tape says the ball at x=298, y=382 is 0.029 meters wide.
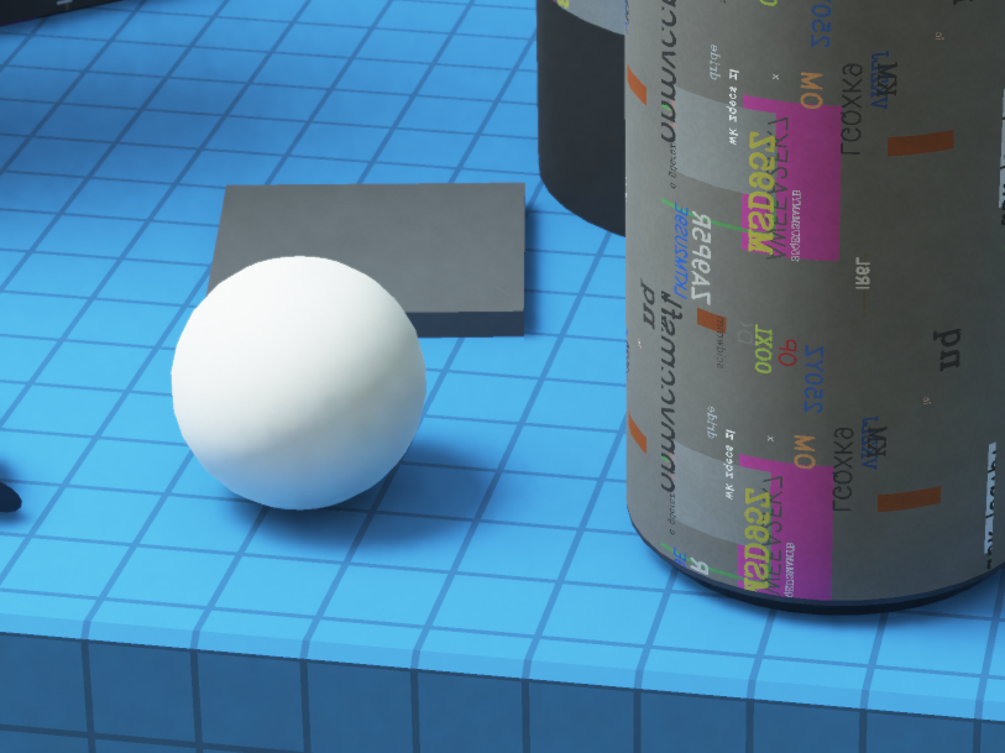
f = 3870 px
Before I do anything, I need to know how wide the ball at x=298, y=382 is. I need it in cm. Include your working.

Actual span ≈ 2.9 cm, as given
No estimate is needed, so the answer is 2.9 cm.
